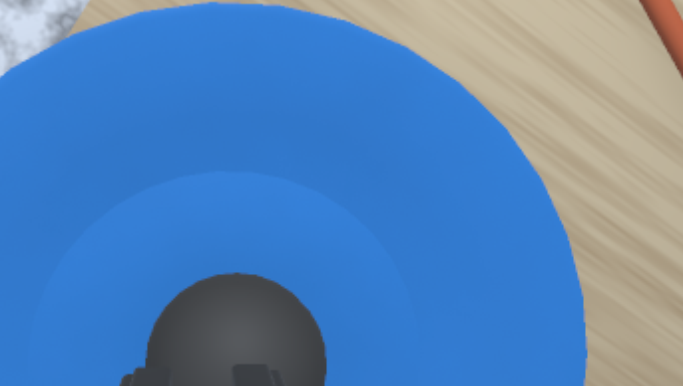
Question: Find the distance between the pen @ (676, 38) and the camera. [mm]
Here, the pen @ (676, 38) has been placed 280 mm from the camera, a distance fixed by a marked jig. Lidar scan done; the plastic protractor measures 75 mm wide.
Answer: 280

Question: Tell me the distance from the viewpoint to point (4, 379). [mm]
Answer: 228

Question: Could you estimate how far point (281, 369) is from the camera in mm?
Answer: 200

